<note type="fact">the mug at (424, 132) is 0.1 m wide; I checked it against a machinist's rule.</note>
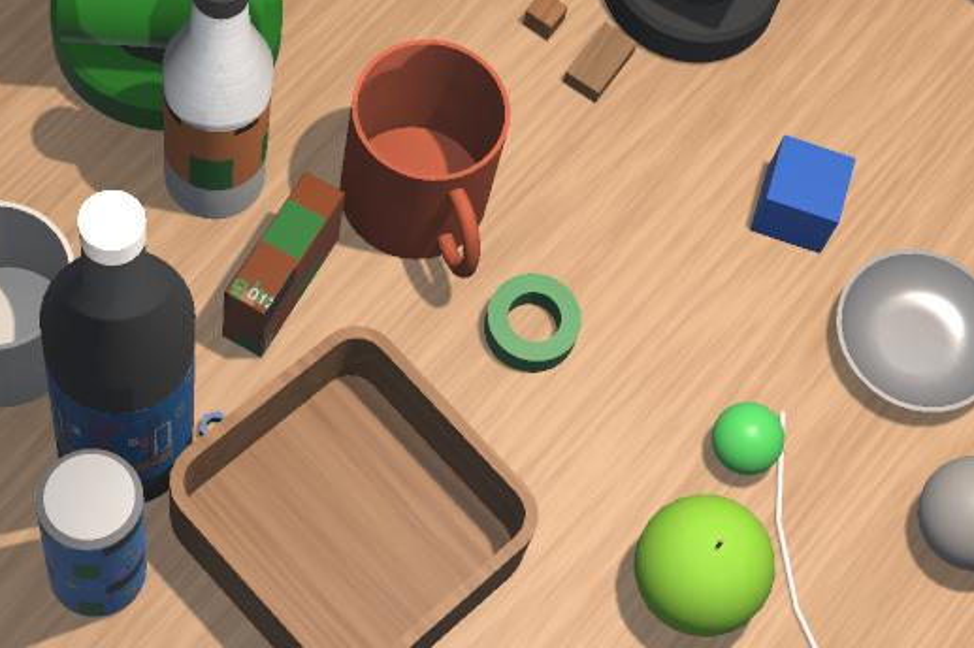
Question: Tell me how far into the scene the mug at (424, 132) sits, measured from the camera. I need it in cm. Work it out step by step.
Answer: True size ≈ 10.0 cm (your figure)
Endpoints: (347, 136), (496, 169)
Size in pixels = √((496 − 347)² + (169 − 136)²) = 153 px
Focal length ≈ 2290 px
Distance = focal length × true size / size in pixels = 2290 × 10.0 / 153 = 149.7 cm
